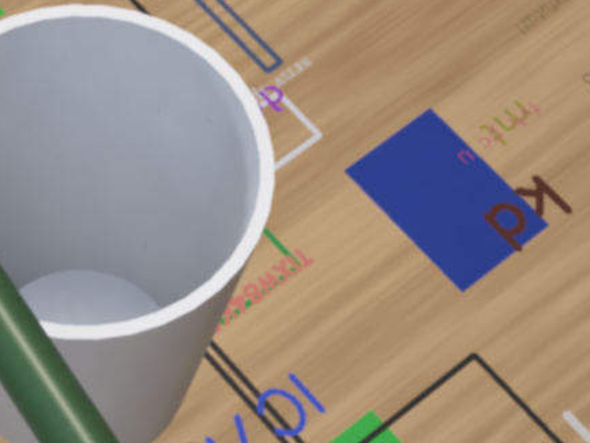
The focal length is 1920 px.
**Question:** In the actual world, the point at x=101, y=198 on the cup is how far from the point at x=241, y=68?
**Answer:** 374mm

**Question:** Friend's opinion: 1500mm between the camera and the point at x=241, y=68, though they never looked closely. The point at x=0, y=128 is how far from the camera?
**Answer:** 456mm

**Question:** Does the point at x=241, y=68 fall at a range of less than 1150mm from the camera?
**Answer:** yes

